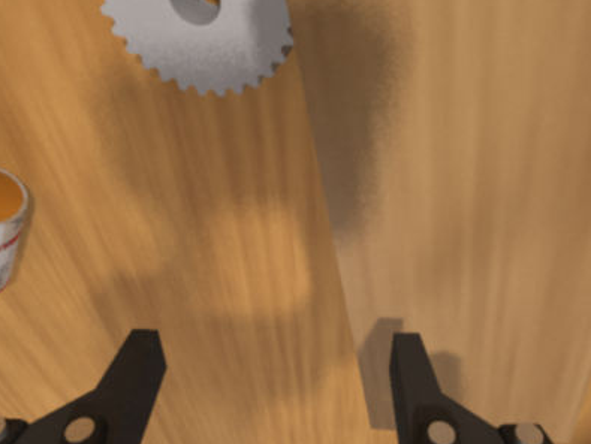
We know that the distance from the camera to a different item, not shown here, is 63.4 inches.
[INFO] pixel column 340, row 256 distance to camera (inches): 4.2
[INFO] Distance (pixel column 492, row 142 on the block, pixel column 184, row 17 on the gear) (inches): 3.8
